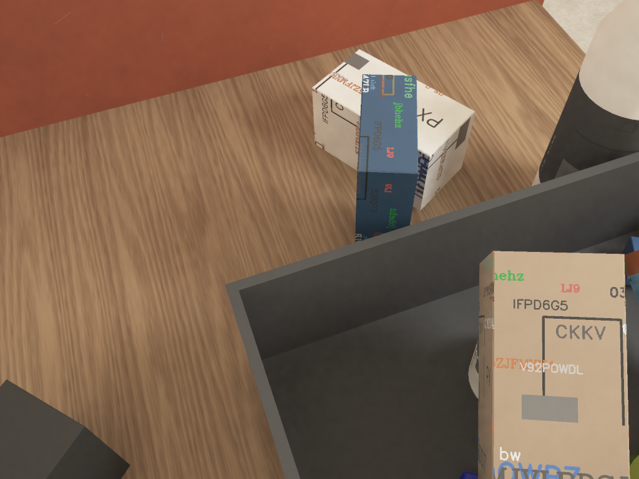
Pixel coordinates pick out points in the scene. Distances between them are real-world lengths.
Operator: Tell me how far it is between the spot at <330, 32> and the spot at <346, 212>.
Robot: 0.227 m.
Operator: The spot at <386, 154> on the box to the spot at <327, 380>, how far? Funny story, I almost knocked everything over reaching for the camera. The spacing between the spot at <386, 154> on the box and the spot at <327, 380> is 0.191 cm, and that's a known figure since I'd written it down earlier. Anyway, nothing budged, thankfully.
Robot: I think there's been a mix-up: it looks like 0.191 m, not 0.191 cm.
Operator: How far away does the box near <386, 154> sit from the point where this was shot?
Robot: 0.386 m.
